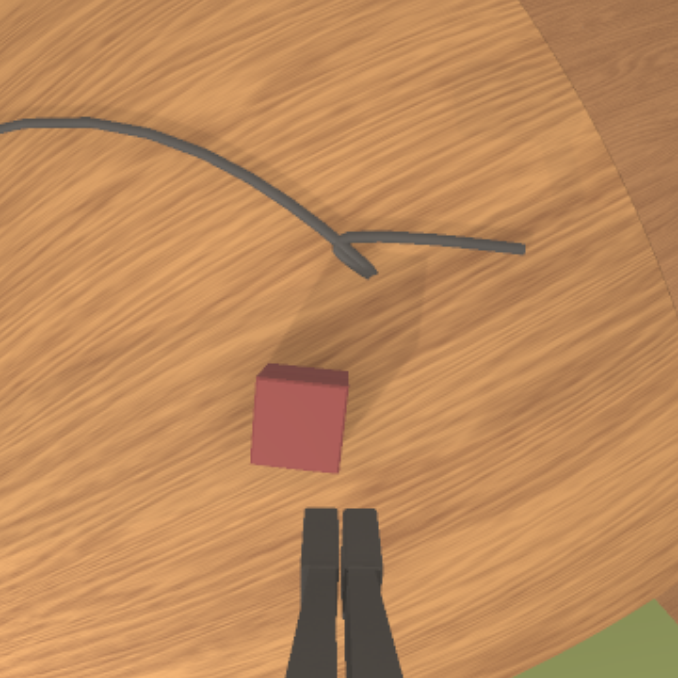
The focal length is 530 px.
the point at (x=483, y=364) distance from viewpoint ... 11.1 in
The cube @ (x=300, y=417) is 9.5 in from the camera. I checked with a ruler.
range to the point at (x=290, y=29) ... 10.3 in
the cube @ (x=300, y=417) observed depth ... 9.5 in
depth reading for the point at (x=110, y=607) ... 11.9 in
